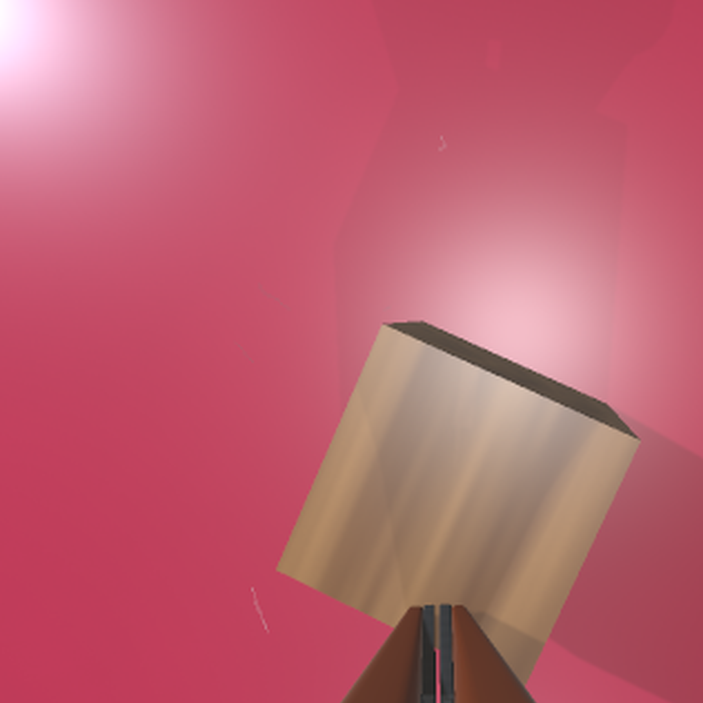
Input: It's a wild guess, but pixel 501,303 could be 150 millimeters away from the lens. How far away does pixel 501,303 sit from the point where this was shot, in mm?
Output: roughly 140 millimeters
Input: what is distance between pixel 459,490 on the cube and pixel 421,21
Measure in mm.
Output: roughly 95 millimeters
